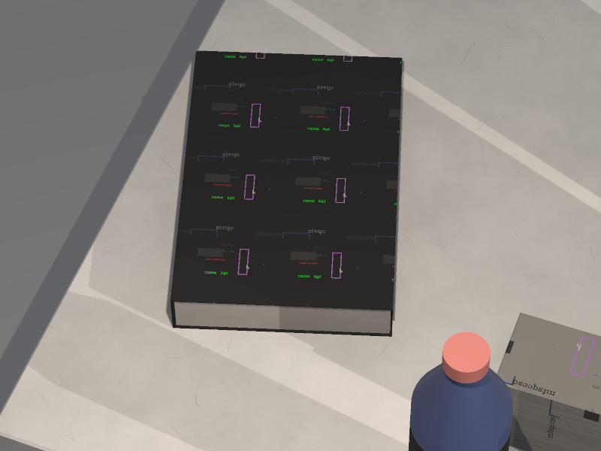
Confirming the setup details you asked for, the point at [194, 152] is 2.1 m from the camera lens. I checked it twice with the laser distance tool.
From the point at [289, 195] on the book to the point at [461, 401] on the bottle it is 0.37 m.
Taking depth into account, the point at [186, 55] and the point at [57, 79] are 0.18 m apart.
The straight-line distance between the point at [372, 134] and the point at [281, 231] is 0.13 m.
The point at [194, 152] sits 2.1 m from the camera.
